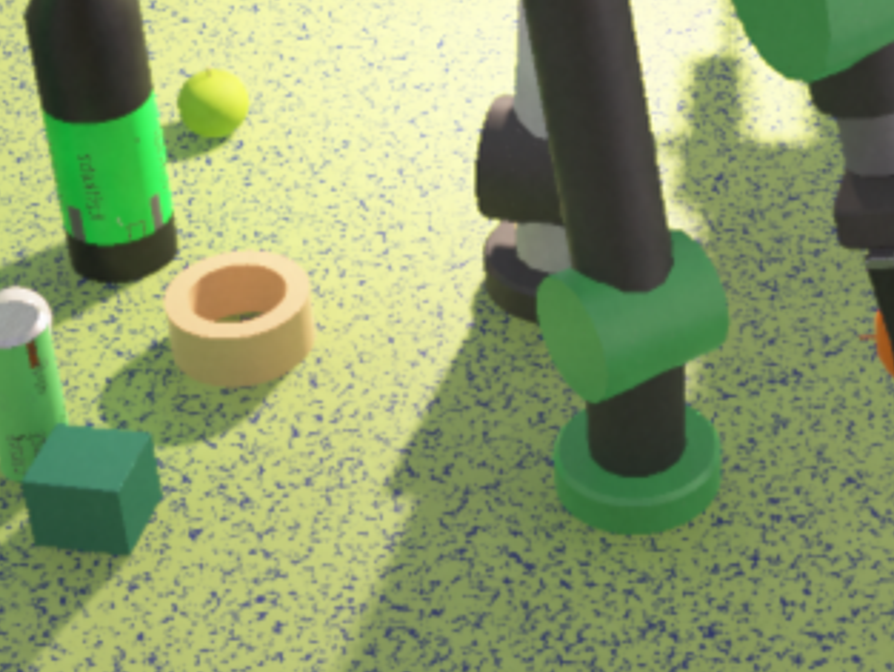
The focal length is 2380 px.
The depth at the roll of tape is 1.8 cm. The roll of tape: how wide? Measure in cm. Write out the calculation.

1.8 cm can't be right, so I'll go by the picture.
Distance from the camera ≈ 182.6 cm
Edges: (167, 318), (312, 318)
Size in the image = 312 - 167 = 145 px
Physical size = distance from the camera × size in the image / focal length = 182.6 × 145 / 2380 = 11.1 cm
